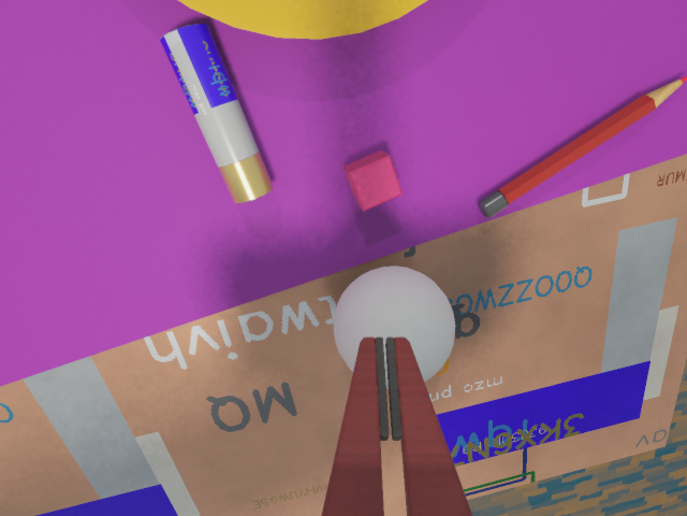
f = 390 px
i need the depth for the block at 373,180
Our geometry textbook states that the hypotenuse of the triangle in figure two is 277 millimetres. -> 165 millimetres
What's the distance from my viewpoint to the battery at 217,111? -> 146 millimetres
